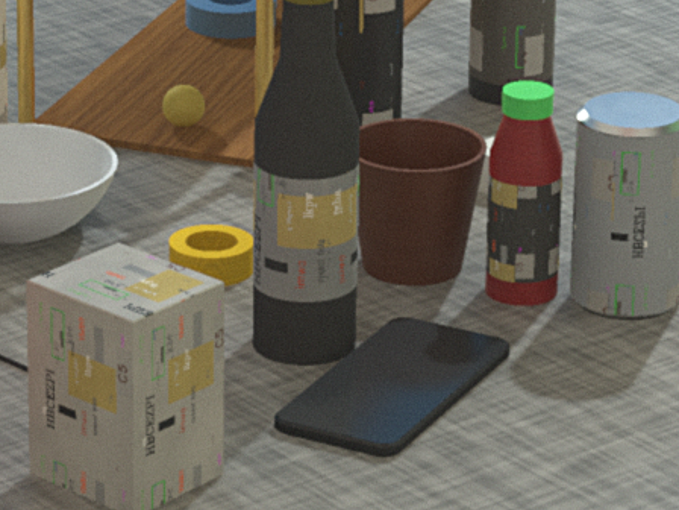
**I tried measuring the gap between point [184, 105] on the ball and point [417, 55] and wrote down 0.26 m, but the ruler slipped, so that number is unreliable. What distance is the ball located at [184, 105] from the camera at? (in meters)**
2.51

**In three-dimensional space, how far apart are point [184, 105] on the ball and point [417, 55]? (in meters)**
0.23

